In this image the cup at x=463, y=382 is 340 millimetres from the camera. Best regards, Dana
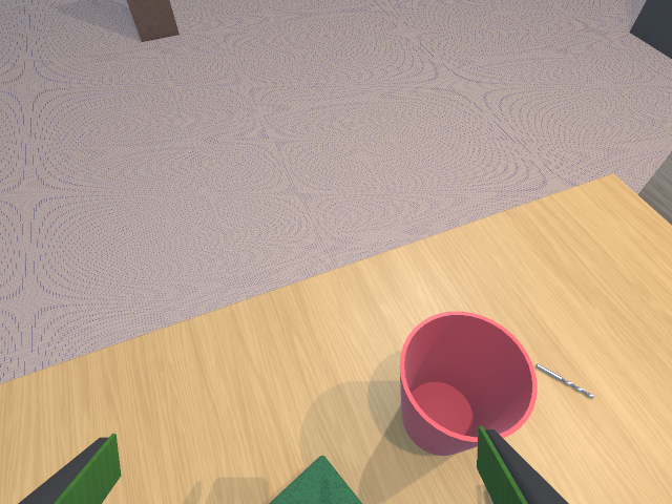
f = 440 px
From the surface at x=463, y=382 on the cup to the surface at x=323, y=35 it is 1863 millimetres.
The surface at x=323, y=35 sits 1885 millimetres from the camera.
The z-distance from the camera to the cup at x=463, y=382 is 340 millimetres.
